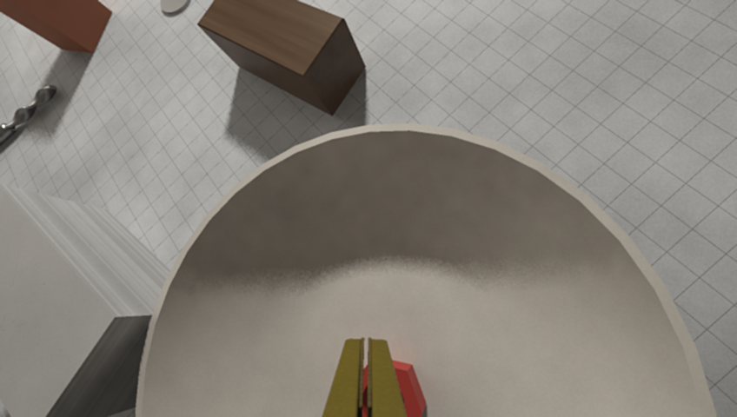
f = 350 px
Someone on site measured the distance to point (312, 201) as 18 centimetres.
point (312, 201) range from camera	18 centimetres
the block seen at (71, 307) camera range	15.5 centimetres
